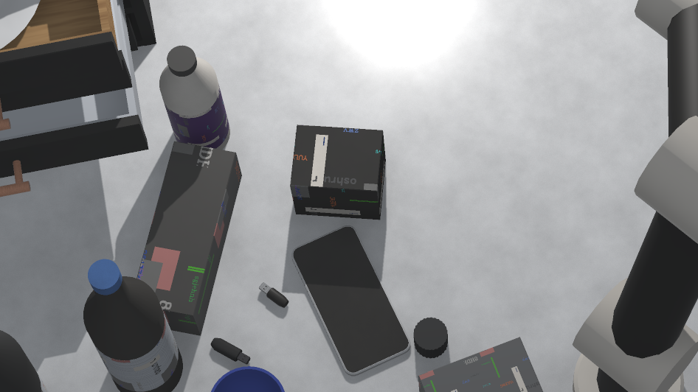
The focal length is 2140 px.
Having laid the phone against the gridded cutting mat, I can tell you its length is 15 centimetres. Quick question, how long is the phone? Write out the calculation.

Real size = 15.0 cm (as stated)
There's nothing to calculate: the length is 15.0 cm.
